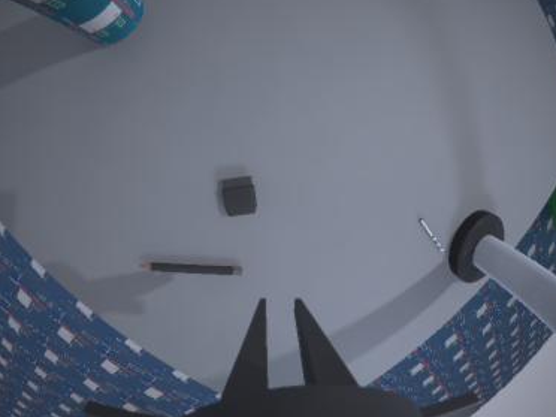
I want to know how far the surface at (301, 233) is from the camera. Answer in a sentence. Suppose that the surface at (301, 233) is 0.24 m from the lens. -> That's given as 0.24 m.
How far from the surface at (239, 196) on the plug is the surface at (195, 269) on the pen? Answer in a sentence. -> I get 0.077 m.
